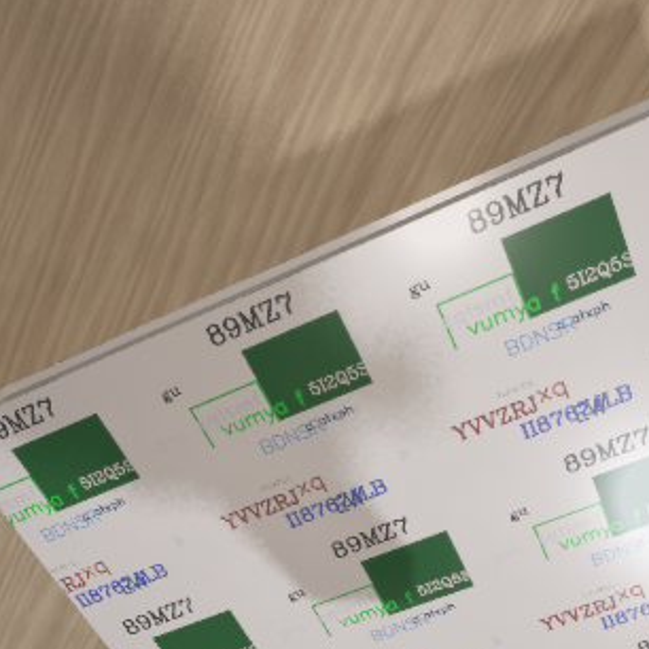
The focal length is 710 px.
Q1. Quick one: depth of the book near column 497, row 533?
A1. Seen from the camera, the book near column 497, row 533 lies at a depth of 15.4 cm.

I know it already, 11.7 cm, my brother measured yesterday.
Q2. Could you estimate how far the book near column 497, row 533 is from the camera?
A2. Along the camera's viewing axis, the book near column 497, row 533 is 11.7 cm out.

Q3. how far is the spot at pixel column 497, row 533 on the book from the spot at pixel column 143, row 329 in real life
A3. In the real scene, the spot at pixel column 497, row 533 on the book and the spot at pixel column 143, row 329 are separated by 7.2 cm, point to point.

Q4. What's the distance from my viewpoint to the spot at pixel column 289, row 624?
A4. The spot at pixel column 289, row 624 is at a depth of 12.8 cm.

